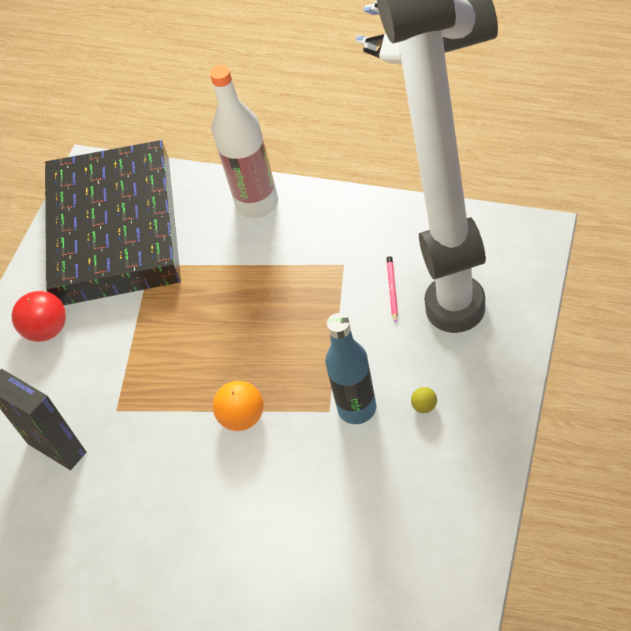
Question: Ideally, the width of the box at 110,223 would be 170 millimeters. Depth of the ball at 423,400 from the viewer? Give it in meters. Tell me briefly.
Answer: In camera coordinates, the ball at 423,400 has a depth of 1.59 m.

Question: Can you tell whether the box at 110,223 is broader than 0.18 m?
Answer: yes

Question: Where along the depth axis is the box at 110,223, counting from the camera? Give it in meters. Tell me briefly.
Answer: In camera coordinates, the box at 110,223 has a depth of 1.79 m.

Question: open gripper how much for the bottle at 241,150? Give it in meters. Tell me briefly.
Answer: Edge to edge, the bottle at 241,150 spans 0.07 m.

